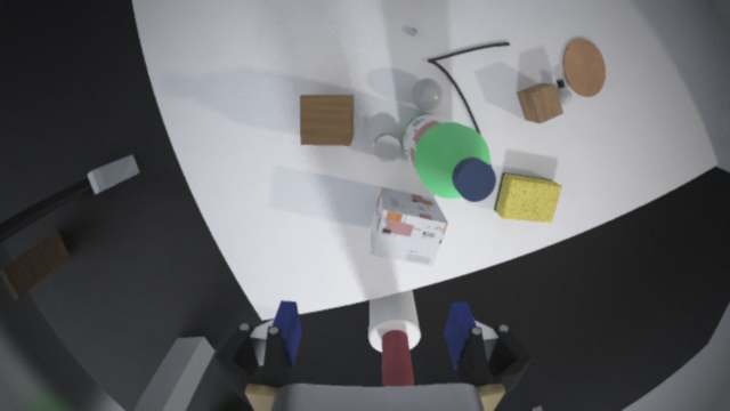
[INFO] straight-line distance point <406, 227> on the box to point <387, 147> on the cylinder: 10.1 cm.
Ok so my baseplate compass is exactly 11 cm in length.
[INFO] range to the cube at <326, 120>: 30.9 cm.
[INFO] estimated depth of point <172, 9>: 29.8 cm.
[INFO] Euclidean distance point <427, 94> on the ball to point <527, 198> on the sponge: 19.9 cm.
